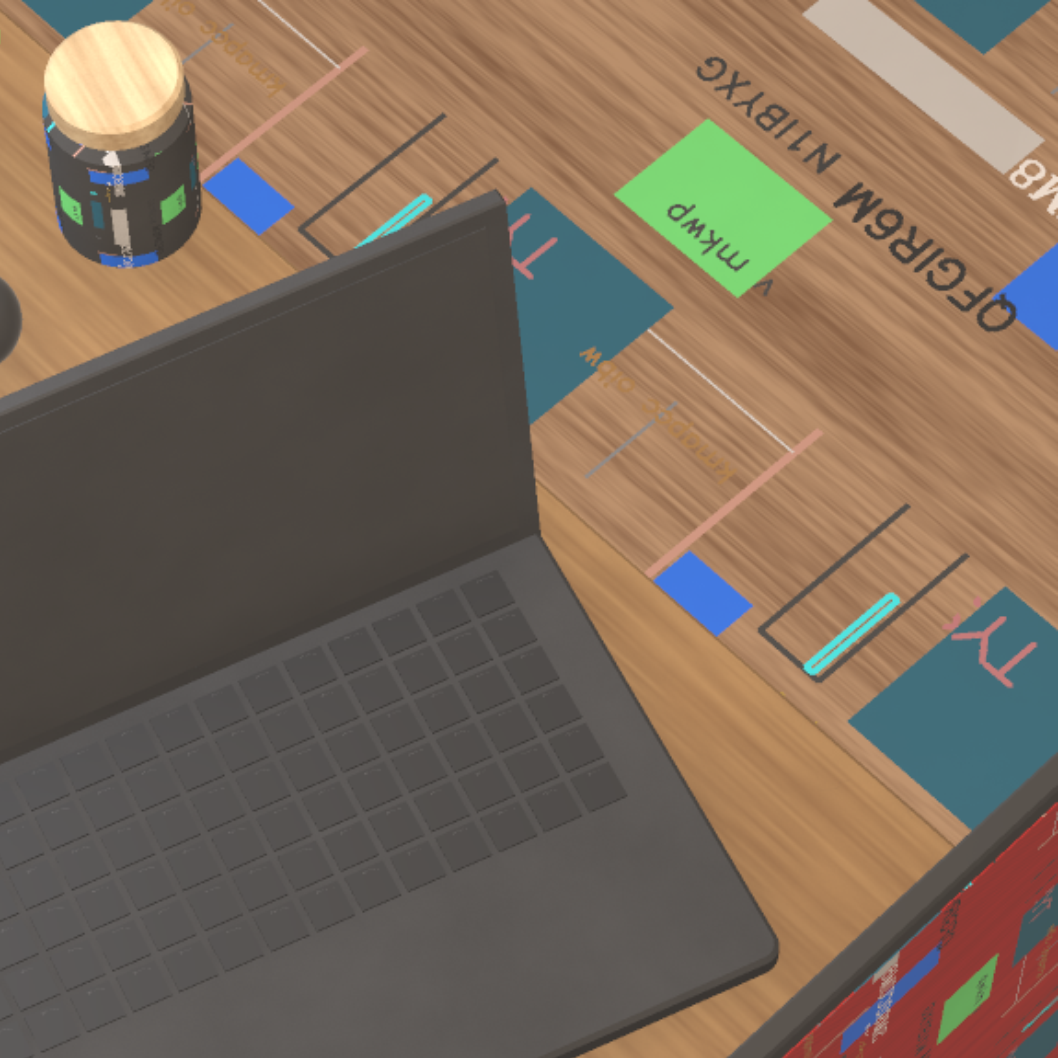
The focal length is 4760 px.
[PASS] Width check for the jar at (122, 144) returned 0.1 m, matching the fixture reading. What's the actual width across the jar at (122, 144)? 0.1 m
